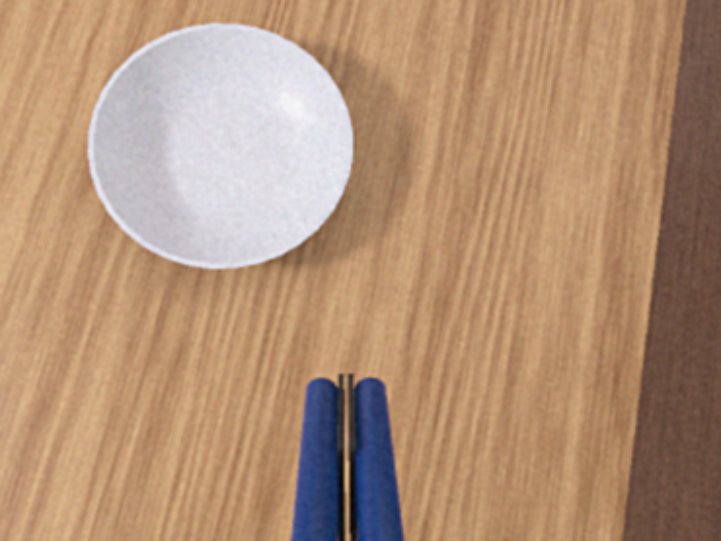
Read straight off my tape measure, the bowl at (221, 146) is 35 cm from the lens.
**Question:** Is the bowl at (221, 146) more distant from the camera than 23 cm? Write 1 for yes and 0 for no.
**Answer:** 1

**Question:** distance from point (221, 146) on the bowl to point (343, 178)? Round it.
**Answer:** I get 8 cm.

